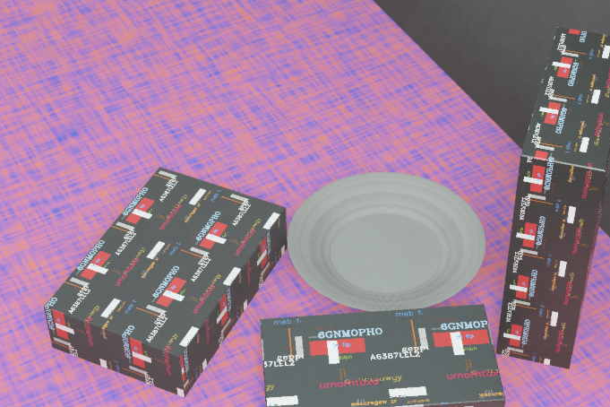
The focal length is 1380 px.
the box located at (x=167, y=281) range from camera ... 43 inches
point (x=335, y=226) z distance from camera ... 47 inches
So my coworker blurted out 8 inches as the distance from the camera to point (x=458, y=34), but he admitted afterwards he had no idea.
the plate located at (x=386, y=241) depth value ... 47 inches
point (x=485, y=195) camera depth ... 49 inches
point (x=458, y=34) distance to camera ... 61 inches
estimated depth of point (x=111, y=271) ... 43 inches
